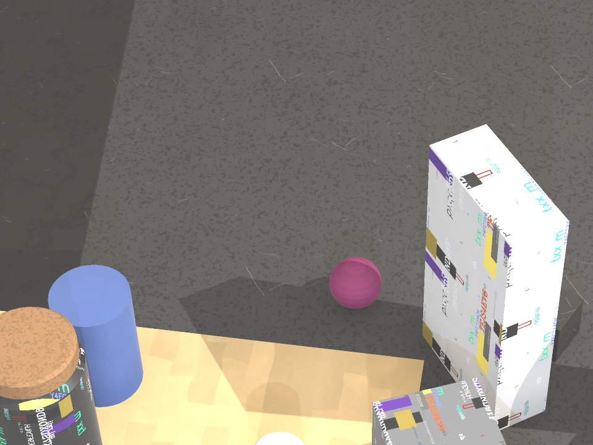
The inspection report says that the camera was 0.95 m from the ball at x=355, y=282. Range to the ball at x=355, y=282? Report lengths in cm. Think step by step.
Distance = 95.0 cm, as given
So the depth is 95.0 cm.
